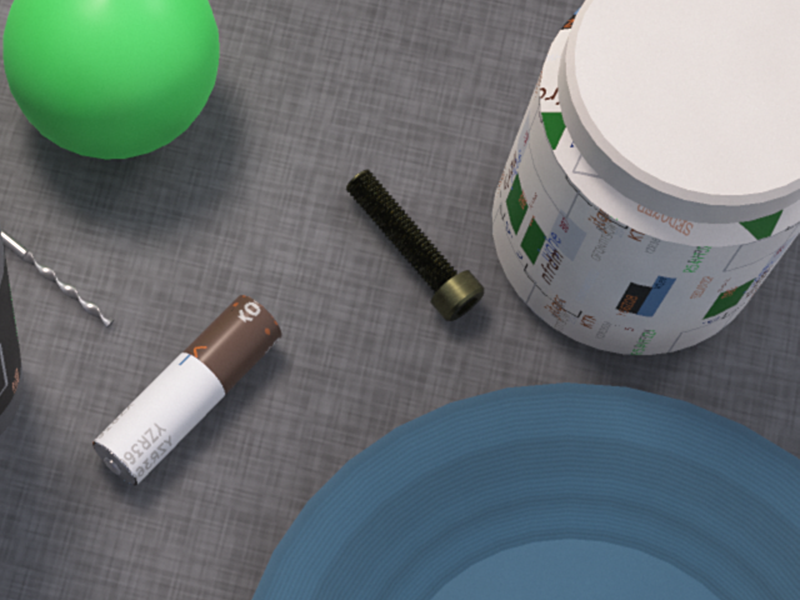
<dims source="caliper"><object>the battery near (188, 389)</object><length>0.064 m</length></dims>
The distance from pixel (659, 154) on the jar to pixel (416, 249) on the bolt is 0.102 m.
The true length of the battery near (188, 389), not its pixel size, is 0.064 m.
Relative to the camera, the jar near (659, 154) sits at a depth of 0.483 m.
